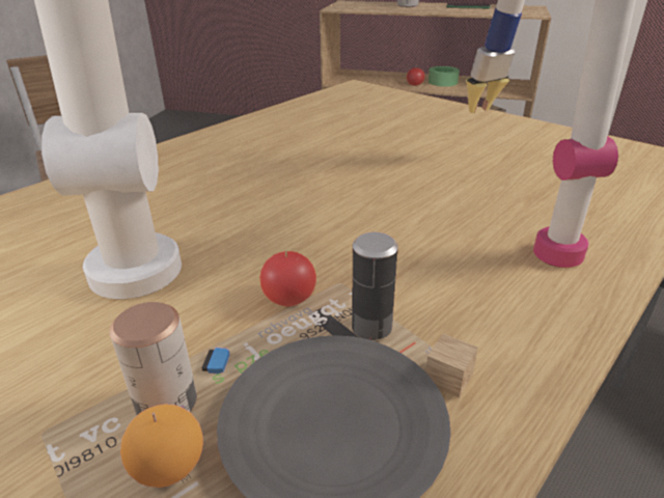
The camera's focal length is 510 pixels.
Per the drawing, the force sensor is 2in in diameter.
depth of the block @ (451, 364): 22in.
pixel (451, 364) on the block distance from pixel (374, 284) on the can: 5in.
